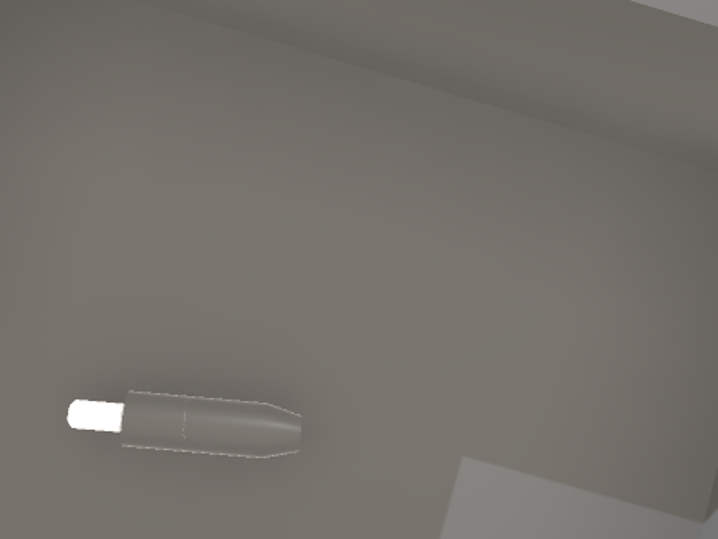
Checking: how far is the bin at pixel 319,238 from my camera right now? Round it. 19 cm
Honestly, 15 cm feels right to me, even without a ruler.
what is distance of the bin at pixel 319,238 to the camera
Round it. 19 cm
